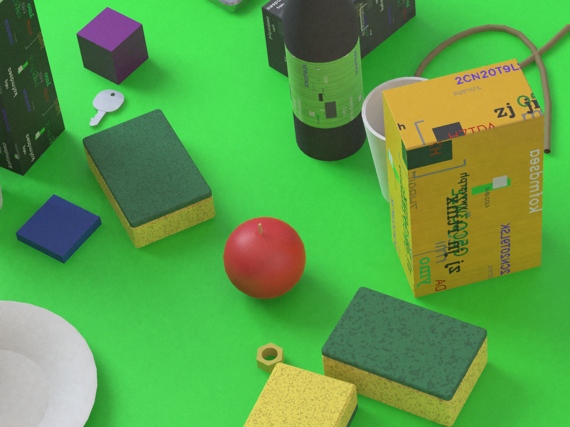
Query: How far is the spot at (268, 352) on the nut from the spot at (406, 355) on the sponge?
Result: approx. 0.12 m
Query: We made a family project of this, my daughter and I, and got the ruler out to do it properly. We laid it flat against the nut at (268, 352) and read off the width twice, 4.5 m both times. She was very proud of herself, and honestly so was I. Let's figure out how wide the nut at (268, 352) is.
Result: About 0.02 m, going by the photo. Is 4.5 m a typo?
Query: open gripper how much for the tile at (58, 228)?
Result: approx. 0.05 m
